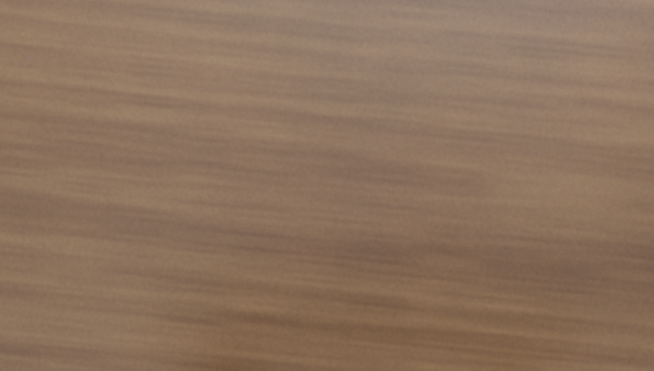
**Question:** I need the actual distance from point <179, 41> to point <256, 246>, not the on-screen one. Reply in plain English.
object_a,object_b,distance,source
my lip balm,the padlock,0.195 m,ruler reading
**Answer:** approx 0.045 m

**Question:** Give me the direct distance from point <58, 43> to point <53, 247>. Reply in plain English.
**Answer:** It comes to 0.043 m.

